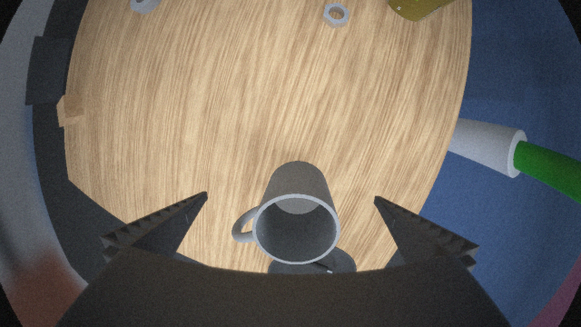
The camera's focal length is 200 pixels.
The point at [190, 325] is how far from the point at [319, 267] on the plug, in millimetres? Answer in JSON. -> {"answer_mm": 256}
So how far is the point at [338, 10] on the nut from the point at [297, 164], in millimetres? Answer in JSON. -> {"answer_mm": 178}
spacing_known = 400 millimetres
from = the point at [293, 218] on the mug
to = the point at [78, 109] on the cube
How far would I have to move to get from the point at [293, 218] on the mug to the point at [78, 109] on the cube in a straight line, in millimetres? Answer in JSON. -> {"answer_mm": 400}
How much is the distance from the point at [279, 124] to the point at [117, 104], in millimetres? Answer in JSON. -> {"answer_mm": 237}
